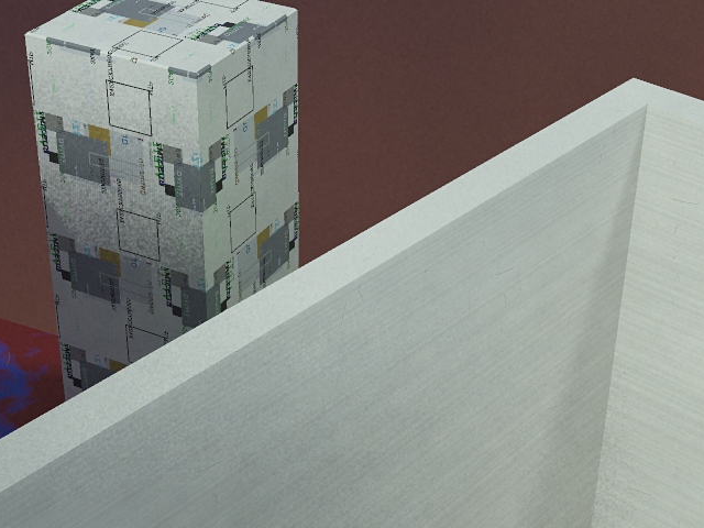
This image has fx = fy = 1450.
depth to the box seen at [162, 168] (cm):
51
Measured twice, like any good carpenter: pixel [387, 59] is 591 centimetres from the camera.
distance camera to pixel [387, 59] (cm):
591
